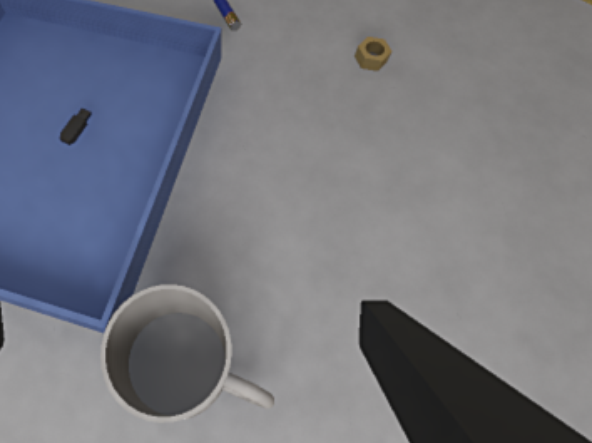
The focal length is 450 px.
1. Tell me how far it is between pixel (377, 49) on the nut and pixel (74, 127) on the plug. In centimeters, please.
34.3
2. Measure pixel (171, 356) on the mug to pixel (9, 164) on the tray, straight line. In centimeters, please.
25.1
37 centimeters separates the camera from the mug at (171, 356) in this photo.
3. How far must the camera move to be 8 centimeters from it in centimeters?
29
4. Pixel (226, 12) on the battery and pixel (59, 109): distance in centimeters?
22.2
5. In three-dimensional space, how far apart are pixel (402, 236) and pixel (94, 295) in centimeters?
28.5
